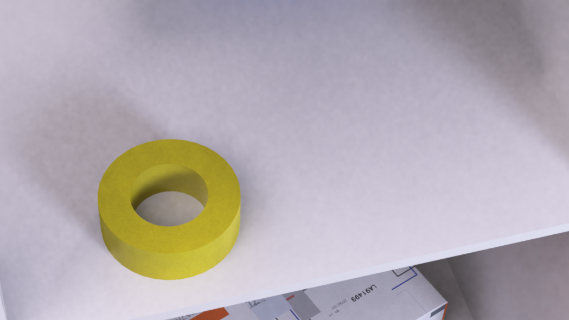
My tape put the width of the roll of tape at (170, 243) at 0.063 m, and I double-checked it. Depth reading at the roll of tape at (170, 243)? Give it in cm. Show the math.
Real size ≈ 6.3 cm (as stated)
Endpoints: (98, 209), (240, 209)
Size in the image = 240 − 98 = 142 px
Focal length ≈ 1330 px
Depth = focal length × real size ÷ size in the image = 1330 × 6.3 ÷ 142 = 59.0 cm
